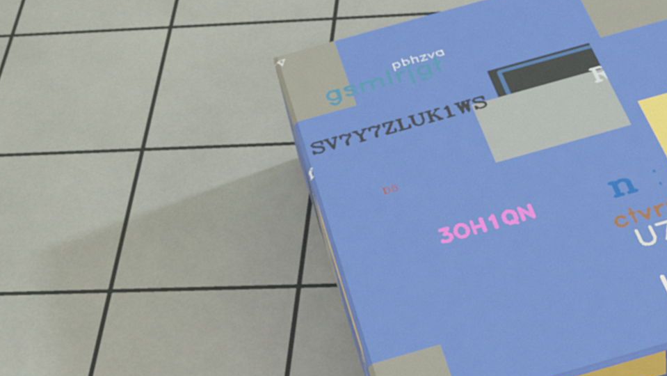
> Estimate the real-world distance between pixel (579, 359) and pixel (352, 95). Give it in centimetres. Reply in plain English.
About 7.1 cm apart.
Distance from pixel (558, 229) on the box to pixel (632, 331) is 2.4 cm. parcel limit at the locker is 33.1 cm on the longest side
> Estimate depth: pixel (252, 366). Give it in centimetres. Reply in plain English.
29.4 cm.
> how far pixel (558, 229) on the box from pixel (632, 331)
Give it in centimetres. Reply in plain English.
2.4 cm
